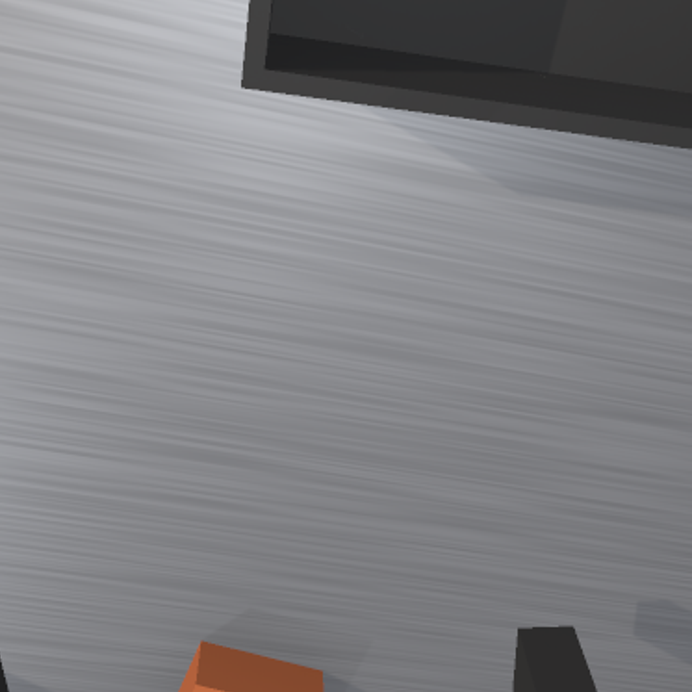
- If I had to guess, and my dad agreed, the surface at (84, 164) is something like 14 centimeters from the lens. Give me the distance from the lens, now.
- Roughly 17.4 centimeters
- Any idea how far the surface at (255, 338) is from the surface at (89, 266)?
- Roughly 3.9 centimeters
